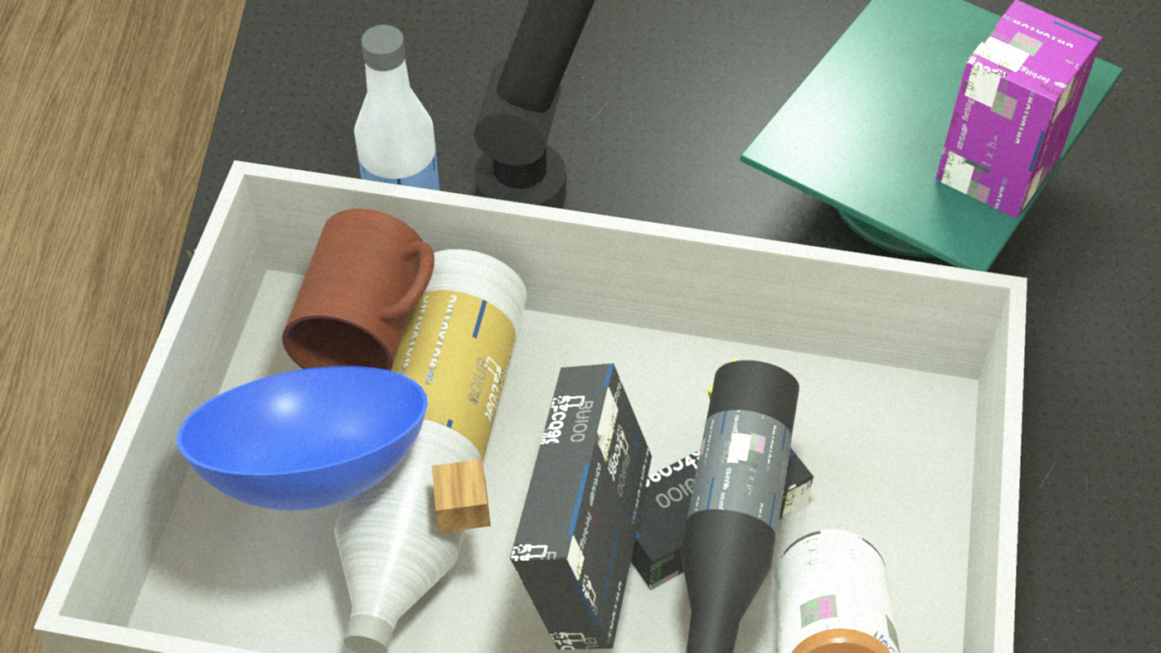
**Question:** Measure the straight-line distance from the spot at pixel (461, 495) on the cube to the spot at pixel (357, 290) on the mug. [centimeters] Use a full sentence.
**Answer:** The Euclidean distance from the spot at pixel (461, 495) on the cube to the spot at pixel (357, 290) on the mug measures 17.6 cm.

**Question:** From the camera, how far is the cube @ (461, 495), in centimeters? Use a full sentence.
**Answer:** The camera sees the cube @ (461, 495) at a depth of 108.3 cm.

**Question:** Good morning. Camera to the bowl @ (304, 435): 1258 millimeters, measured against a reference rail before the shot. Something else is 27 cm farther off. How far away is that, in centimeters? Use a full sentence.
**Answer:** It works out to 152.8 cm.

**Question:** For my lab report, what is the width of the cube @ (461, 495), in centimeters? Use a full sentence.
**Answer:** The width across the cube @ (461, 495) works out to 3.7 cm.

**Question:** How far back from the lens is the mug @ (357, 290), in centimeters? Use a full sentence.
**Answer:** In camera coordinates, the mug @ (357, 290) has a depth of 125.4 cm.

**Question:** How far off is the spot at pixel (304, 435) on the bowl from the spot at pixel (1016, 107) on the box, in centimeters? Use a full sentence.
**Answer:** Measured point to point, the spot at pixel (1016, 107) on the box and the spot at pixel (304, 435) on the bowl are 60.6 cm apart.

